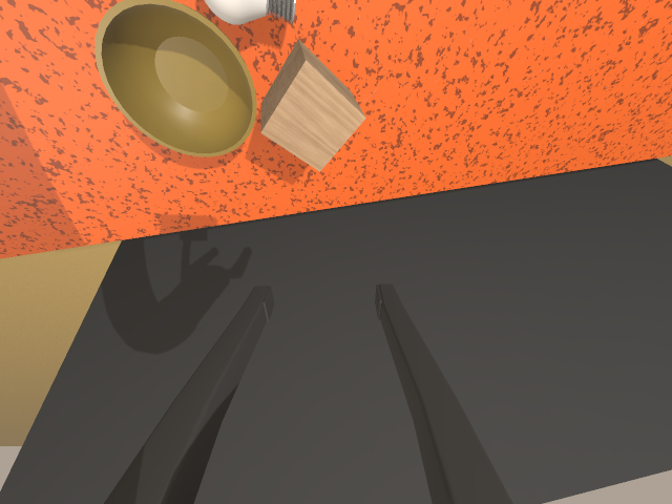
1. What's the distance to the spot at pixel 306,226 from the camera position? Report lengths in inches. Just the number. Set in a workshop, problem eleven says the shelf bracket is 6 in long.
29
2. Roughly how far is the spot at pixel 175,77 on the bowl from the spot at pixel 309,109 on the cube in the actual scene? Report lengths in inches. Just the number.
4
